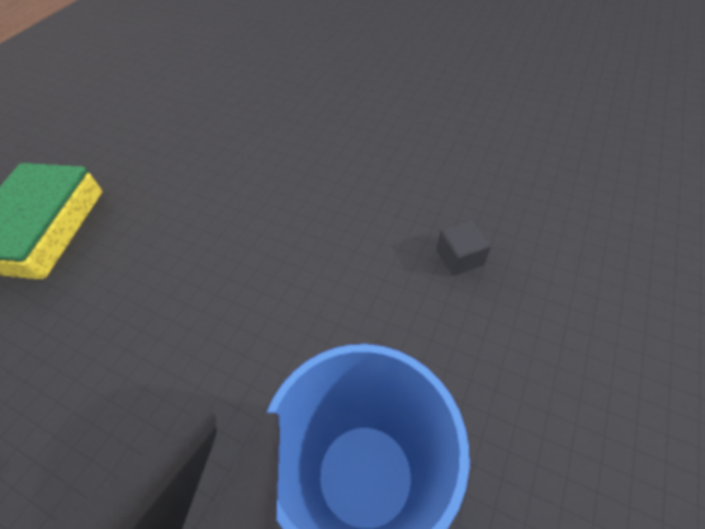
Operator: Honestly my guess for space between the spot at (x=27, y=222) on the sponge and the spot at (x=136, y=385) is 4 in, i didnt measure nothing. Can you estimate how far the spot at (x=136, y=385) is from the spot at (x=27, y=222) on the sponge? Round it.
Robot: ~6 in
